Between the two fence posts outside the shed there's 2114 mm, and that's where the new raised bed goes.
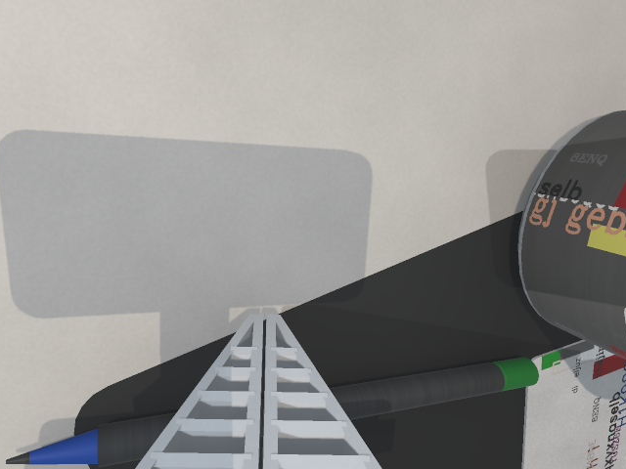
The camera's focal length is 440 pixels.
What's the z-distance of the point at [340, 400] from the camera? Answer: 109 mm.
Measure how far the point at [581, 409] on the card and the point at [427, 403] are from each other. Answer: approx 75 mm
